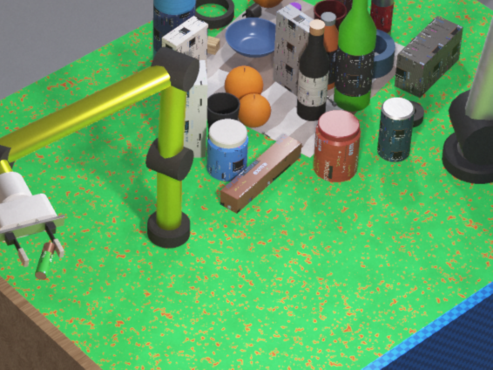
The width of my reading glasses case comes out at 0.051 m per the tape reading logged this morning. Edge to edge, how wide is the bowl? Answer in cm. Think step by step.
Depth ≈ 453.2 cm
Edge pixels: (226, 37), (274, 37)
Size in the image = 274 − 226 = 48 px
Focal length ≈ 2120 px
Actual size = depth × size in the image / focal length = 453.2 × 48 / 2120 = 10.3 cm
